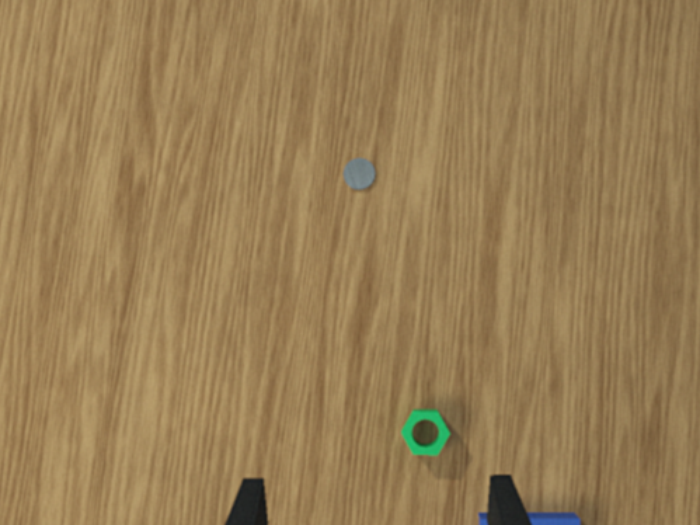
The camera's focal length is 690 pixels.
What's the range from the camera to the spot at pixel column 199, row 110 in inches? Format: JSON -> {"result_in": 18.3}
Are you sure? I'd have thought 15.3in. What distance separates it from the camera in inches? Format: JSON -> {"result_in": 18.3}
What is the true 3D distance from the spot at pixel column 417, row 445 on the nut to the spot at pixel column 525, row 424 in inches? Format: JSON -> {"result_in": 2.7}
